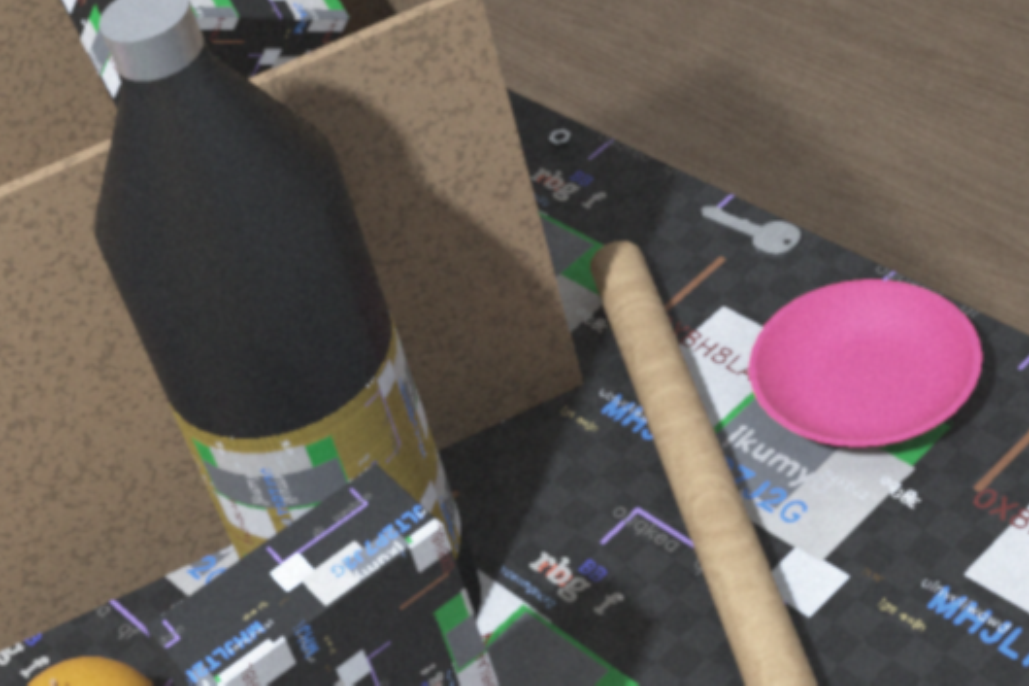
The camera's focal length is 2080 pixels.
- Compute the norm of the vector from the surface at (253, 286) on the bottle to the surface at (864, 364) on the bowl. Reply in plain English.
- The segment joining the surface at (253, 286) on the bottle and the surface at (864, 364) on the bowl has a length of 326 millimetres.
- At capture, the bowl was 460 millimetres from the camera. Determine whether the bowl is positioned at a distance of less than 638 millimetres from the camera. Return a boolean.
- True
